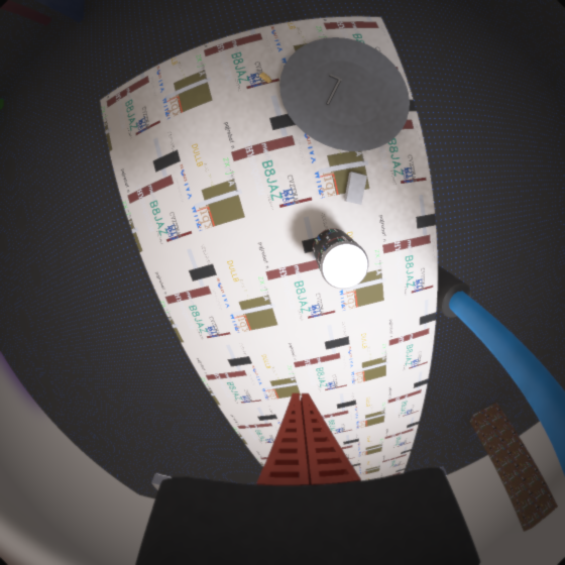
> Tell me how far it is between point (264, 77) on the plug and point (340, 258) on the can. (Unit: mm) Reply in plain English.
Point (264, 77) on the plug and point (340, 258) on the can are 338 millimetres apart.
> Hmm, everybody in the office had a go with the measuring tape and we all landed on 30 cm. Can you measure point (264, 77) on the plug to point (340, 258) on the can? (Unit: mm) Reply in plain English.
The distance from point (264, 77) on the plug to point (340, 258) on the can is 300 millimetres.
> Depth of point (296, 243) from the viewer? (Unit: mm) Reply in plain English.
Seen from the camera, point (296, 243) lies at a depth of 395 millimetres.
